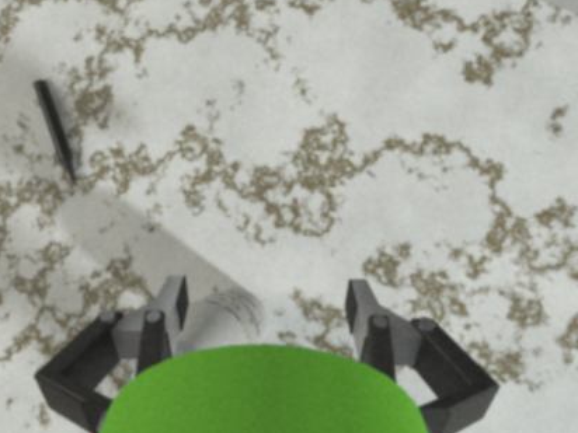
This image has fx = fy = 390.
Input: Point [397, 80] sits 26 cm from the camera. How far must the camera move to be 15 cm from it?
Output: 11 cm
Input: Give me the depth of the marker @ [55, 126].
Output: ~26.7 cm
